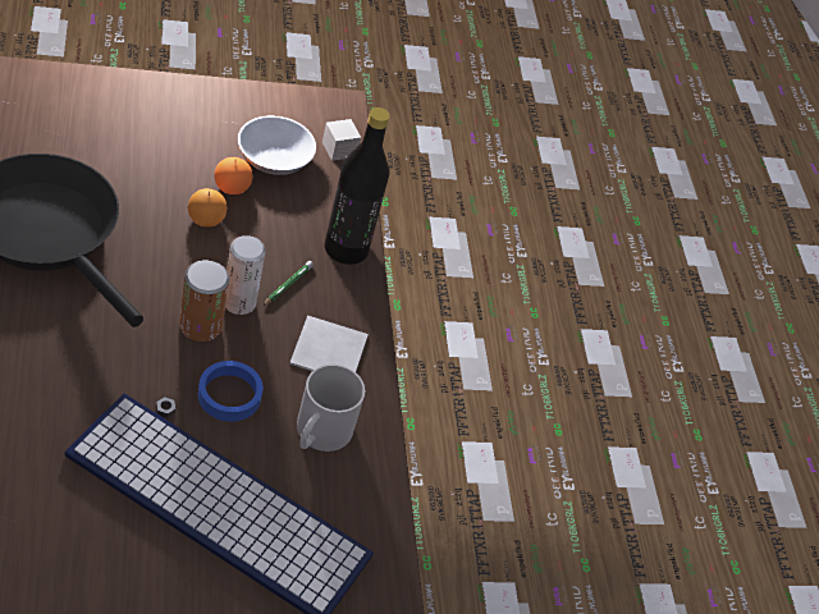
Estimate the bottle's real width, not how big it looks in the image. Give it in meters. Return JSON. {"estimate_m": 0.07}
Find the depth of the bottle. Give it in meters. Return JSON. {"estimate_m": 2.01}
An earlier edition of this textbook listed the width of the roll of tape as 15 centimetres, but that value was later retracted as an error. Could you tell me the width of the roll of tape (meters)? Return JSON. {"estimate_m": 0.09}
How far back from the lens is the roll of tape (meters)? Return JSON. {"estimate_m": 1.93}
